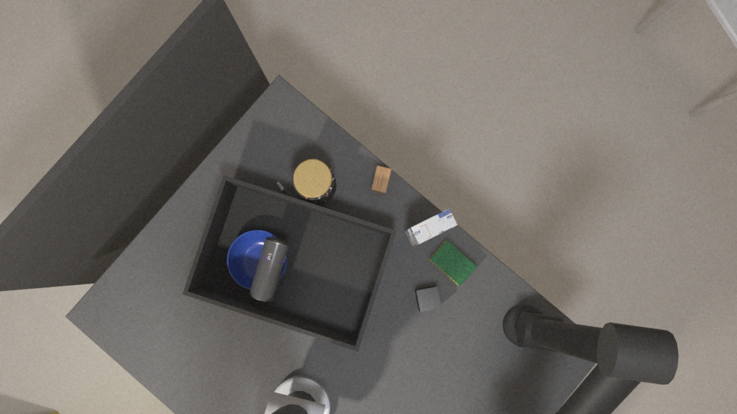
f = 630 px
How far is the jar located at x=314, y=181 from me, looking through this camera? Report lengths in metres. 1.3 m
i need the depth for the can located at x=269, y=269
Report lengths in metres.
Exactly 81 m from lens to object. I think there's been a mix-up: it looks like 1.32 m, not 81 m.
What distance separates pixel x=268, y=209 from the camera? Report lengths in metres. 1.42 m
